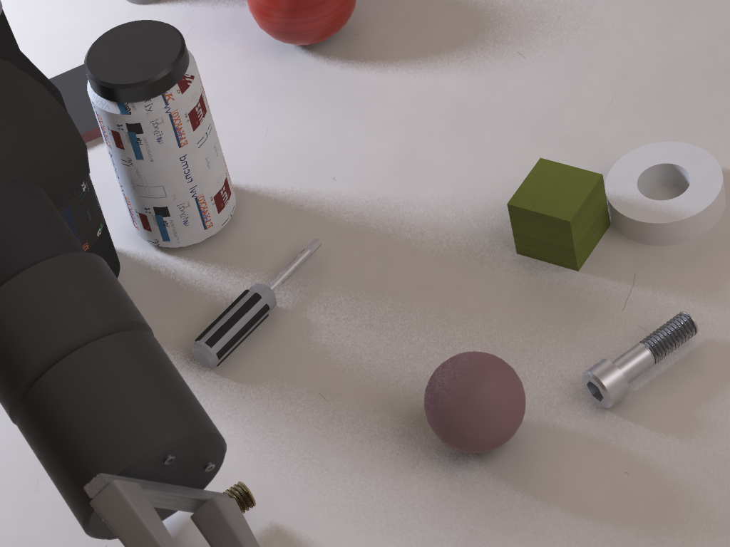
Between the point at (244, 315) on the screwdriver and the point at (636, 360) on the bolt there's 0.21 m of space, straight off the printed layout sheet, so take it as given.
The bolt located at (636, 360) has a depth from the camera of 1.29 m.
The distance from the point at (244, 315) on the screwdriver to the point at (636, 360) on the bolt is 0.21 m.
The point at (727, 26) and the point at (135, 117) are 0.35 m apart.
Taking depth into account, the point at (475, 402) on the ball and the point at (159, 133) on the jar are 0.24 m apart.
